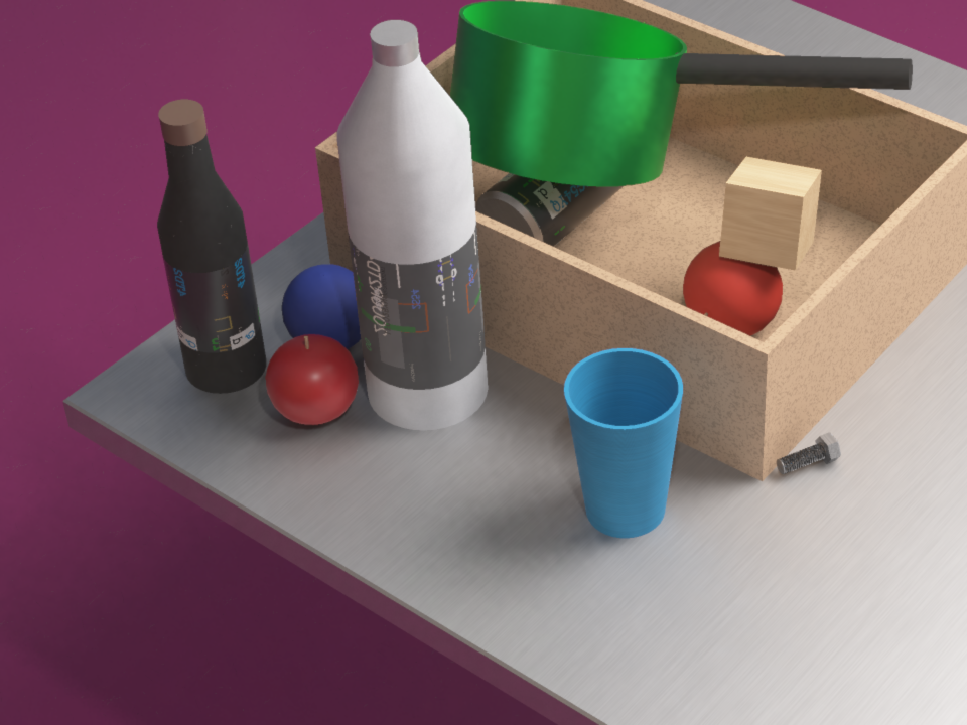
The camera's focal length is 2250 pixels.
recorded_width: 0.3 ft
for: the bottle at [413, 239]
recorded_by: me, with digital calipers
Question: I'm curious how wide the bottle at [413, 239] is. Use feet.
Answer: 0.3 ft

